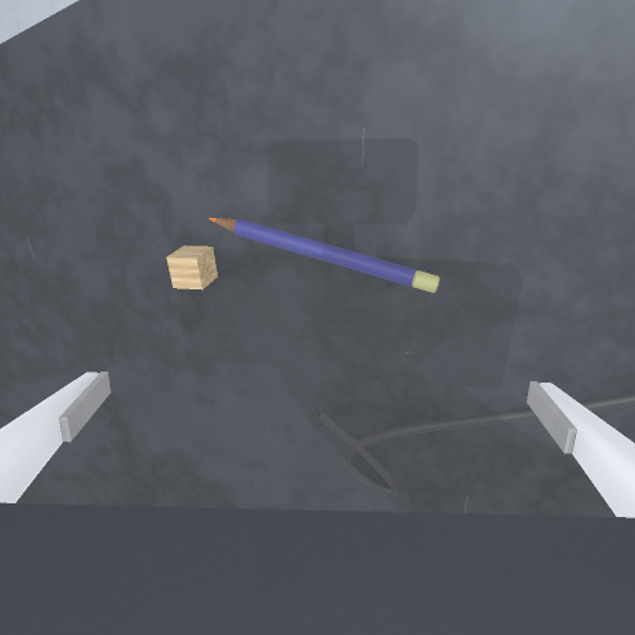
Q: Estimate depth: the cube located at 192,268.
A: 0.308 m
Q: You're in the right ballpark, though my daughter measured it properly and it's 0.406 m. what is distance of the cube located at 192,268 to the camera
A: 0.406 m
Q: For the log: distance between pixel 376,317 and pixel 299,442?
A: 0.167 m
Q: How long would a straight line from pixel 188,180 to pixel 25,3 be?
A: 1.38 m
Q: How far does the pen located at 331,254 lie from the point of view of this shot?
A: 0.382 m
